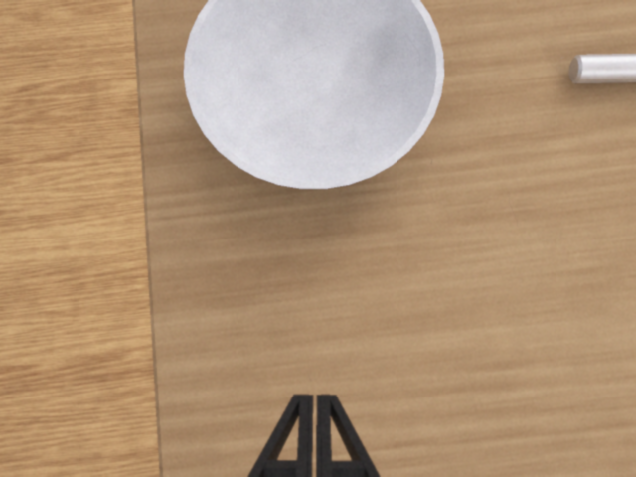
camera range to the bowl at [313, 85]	26.2 centimeters.
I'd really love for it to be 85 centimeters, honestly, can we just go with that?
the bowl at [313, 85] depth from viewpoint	26.2 centimeters.
